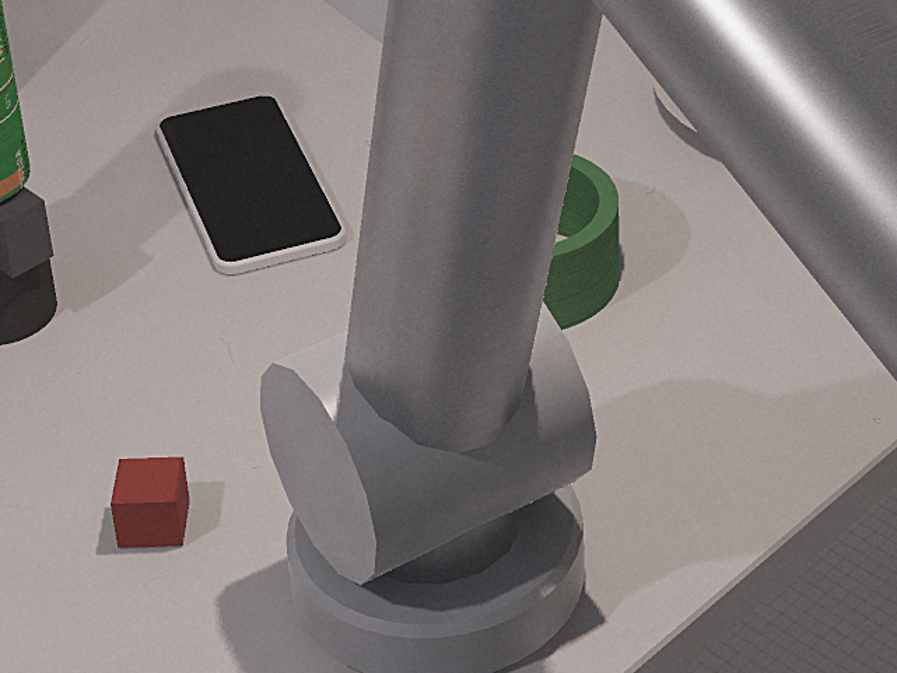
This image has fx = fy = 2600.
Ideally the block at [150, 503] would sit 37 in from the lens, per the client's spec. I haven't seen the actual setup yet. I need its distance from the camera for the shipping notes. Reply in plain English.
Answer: The camera sees the block at [150, 503] at a depth of 46 in.
